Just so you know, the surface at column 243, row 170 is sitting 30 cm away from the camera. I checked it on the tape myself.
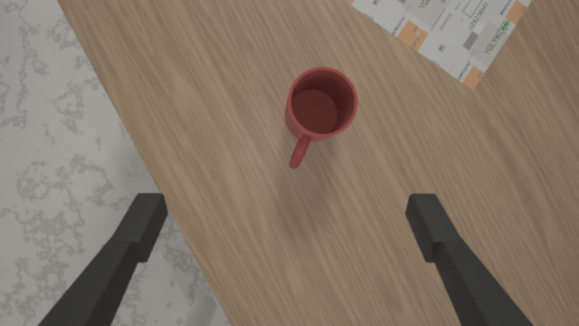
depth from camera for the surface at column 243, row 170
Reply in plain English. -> The distance from the camera to the surface at column 243, row 170 is 30 cm.
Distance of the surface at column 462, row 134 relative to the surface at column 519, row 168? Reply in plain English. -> As the crow flies, the surface at column 519, row 168 to the surface at column 462, row 134 is 6.2 cm.
